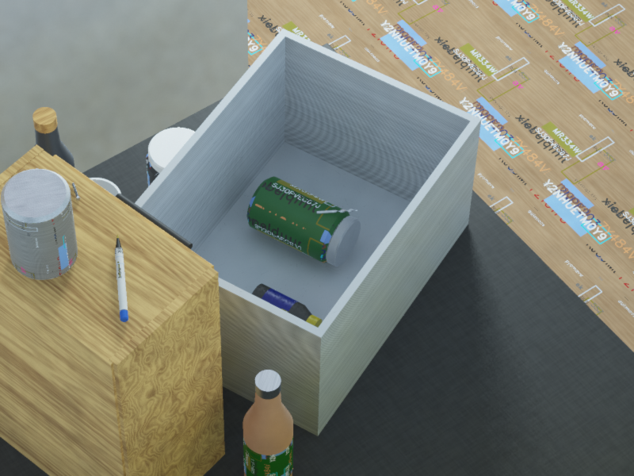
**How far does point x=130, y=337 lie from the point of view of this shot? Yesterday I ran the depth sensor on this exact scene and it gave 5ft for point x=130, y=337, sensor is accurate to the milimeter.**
From what you told me, 5ft.

